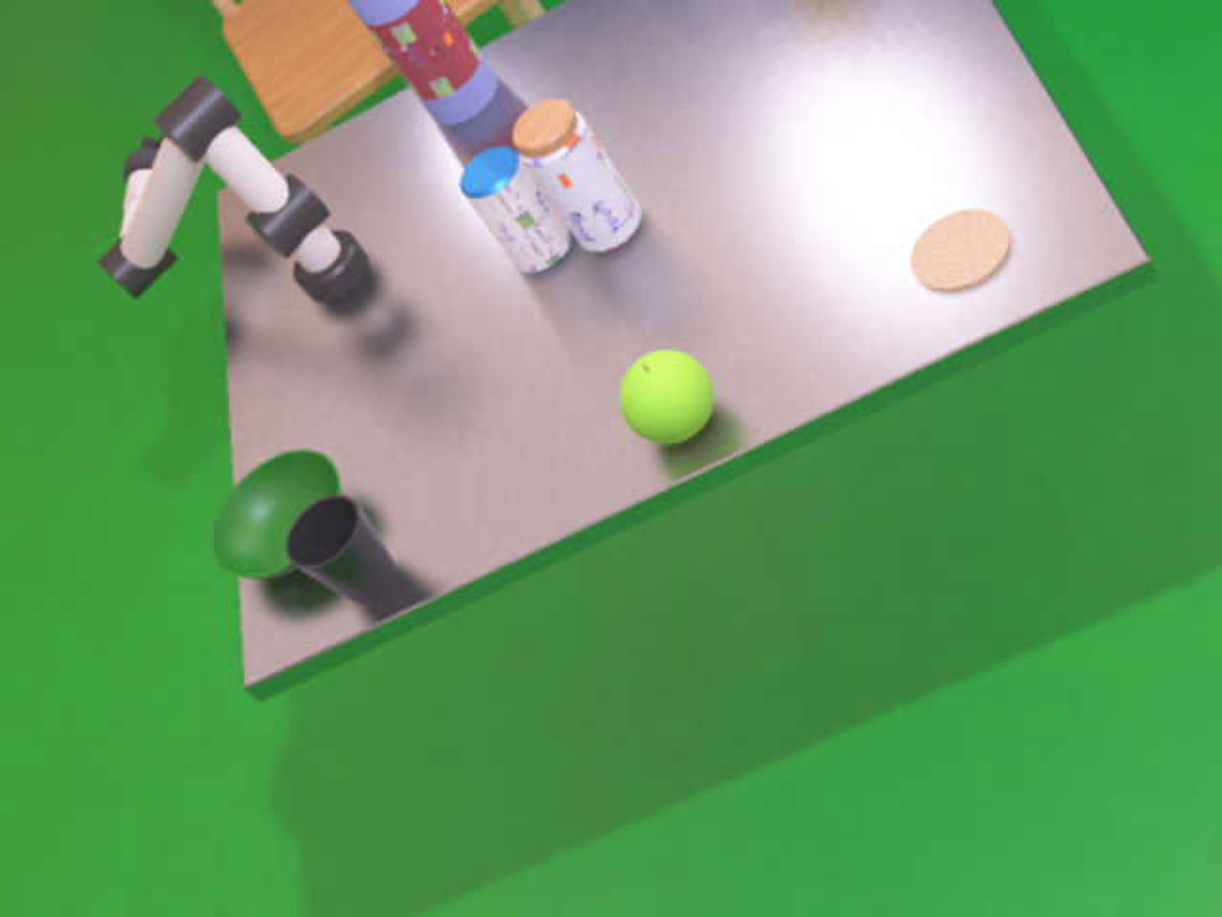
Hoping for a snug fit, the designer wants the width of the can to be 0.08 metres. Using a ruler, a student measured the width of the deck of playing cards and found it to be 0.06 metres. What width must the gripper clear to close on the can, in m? ~0.06 metres.
